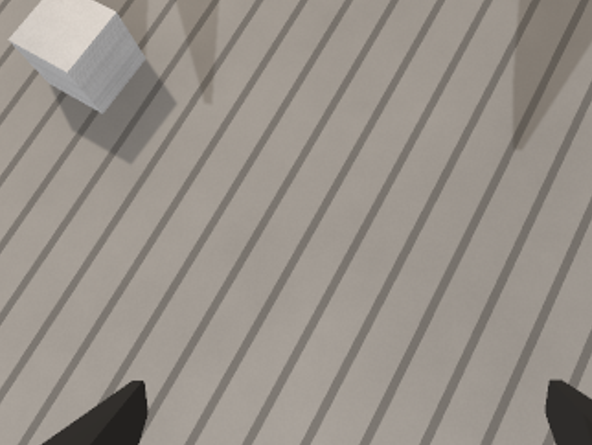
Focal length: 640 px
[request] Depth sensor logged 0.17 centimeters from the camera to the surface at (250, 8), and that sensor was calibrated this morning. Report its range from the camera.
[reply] That 0.17 centimeters doesn't fit this picture. I'd estimate 22.8 centimeters.
